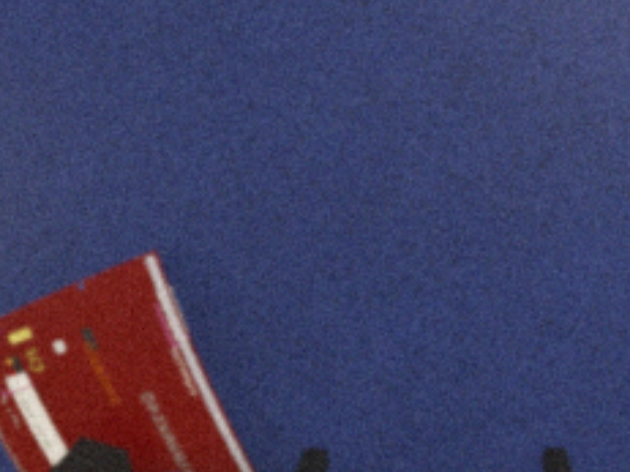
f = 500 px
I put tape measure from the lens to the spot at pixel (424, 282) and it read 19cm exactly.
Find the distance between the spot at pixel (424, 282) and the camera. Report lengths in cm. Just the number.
19
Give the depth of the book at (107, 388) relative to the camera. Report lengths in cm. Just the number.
23.3
